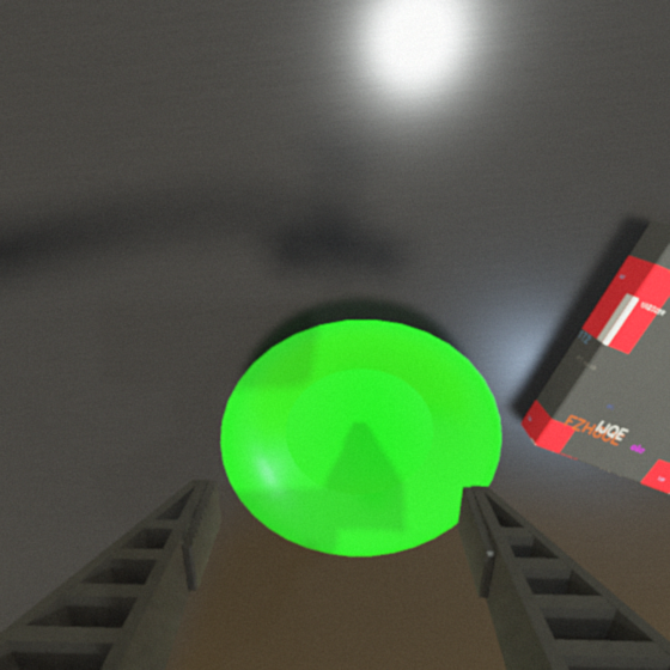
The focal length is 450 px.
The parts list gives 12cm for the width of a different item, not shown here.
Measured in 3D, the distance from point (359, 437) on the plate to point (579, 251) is 14.8cm.
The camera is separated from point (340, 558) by 29.4cm.
